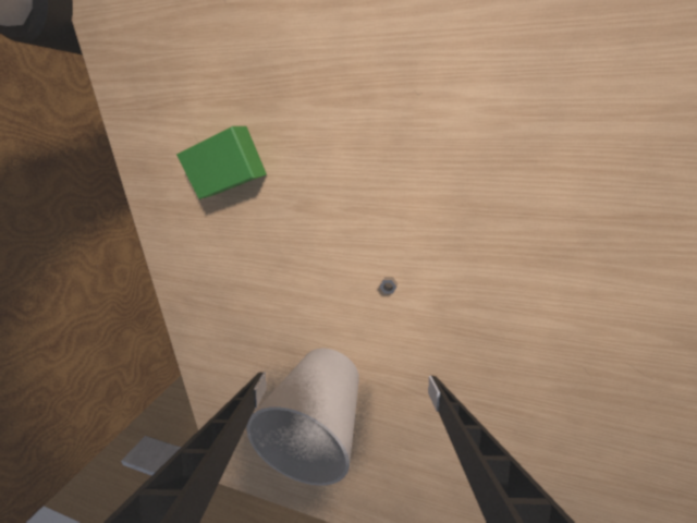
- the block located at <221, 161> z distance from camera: 8.9 in
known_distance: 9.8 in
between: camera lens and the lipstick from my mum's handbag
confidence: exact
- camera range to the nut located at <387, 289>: 9.9 in
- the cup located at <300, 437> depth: 11.2 in
